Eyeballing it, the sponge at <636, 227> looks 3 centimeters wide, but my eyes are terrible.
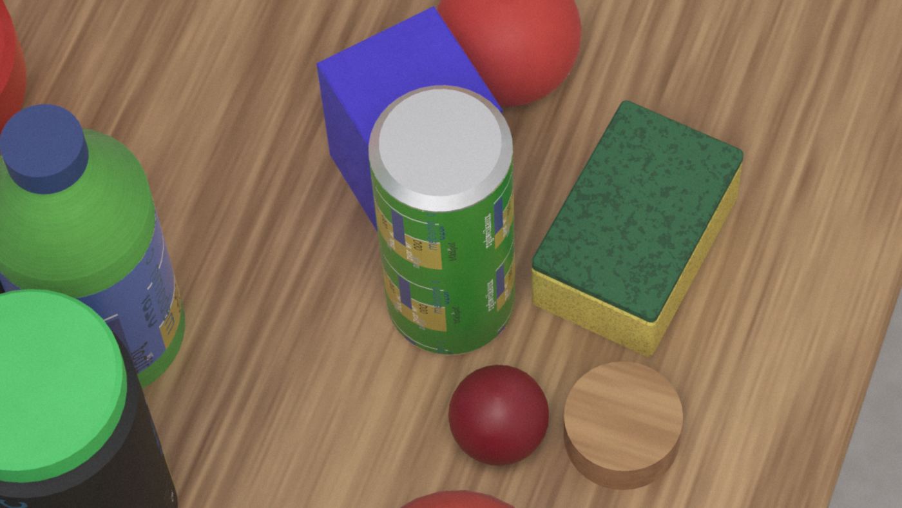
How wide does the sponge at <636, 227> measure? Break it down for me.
Depth ≈ 104.5 cm
Edge pixels: (570, 191), (702, 262)
Apparent size = √((702 - 570)² + (262 - 191)²) = 150 px
Focal length ≈ 2580 px
Actual size = depth × apparent size / focal length = 104.5 × 150 / 2580 = 6.1 cm
